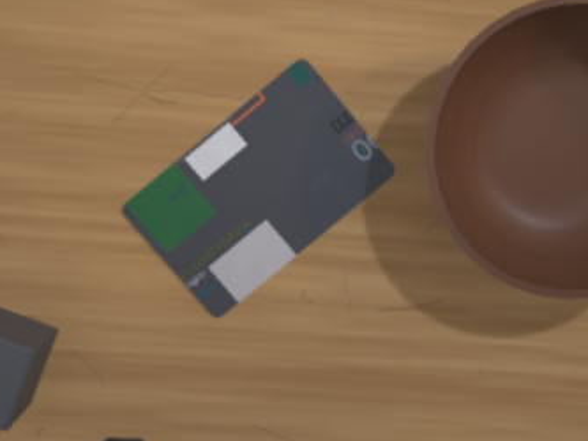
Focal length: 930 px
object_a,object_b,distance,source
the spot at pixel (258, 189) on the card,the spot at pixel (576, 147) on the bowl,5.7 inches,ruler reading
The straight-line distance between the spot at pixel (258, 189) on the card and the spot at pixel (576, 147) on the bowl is 5.7 inches.
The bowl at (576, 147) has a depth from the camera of 16.2 inches.
